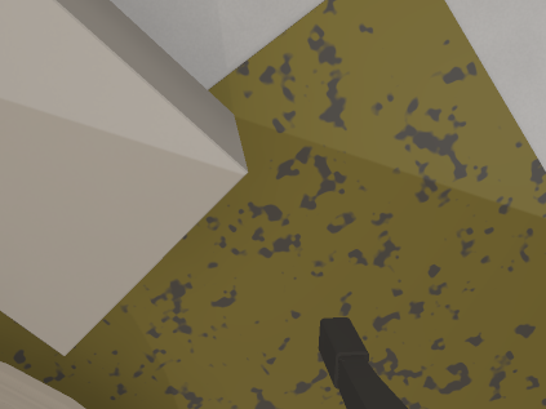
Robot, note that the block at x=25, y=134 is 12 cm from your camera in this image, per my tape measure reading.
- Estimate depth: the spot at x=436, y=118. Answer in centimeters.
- 18.4 cm from the camera.
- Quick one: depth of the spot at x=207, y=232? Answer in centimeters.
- The depth is 18.9 cm.
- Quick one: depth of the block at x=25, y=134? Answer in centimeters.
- 12 cm from the camera.
